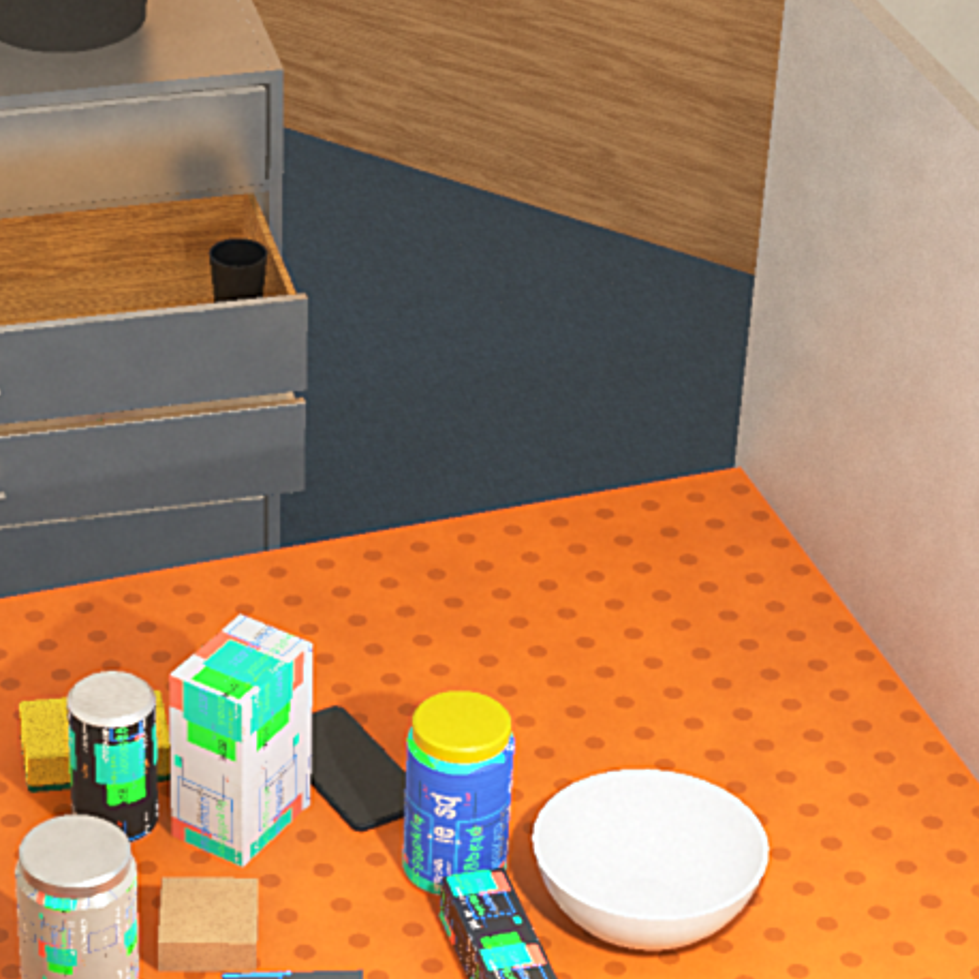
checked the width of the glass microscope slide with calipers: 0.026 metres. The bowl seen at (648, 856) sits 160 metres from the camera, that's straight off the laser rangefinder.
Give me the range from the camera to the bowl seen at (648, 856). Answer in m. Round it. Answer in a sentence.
That 160 metres doesn't fit this picture. I'd estimate 2.6 metres.
